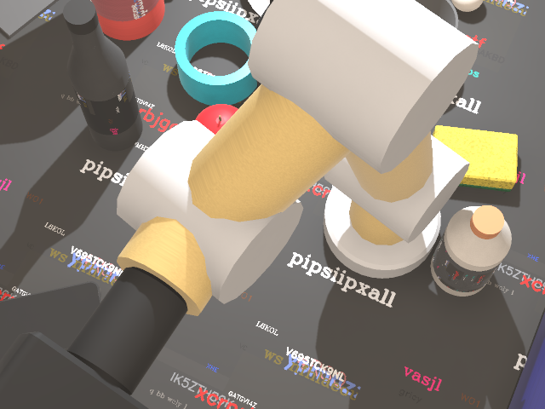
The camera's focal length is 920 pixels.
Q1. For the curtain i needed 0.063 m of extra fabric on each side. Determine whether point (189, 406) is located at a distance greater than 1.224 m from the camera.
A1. No

